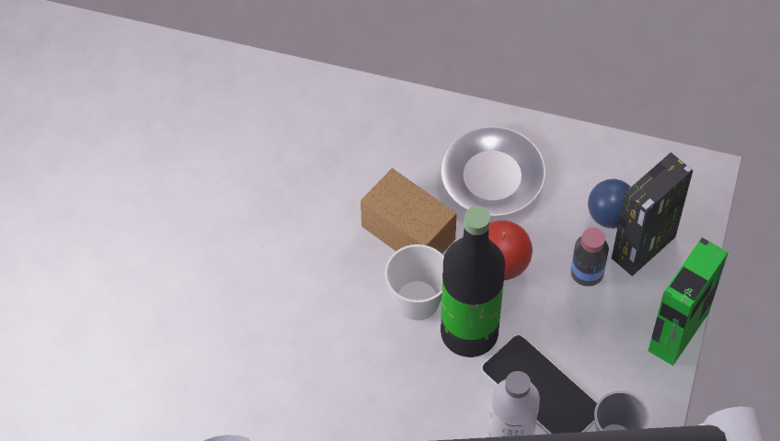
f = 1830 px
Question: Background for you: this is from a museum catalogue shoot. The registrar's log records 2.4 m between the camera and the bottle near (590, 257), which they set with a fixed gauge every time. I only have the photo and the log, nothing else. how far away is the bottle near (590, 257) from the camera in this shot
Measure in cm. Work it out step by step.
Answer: Distance from the camera = 240.0 cm (as stated)
There's nothing to calculate: the depth is 240.0 cm.
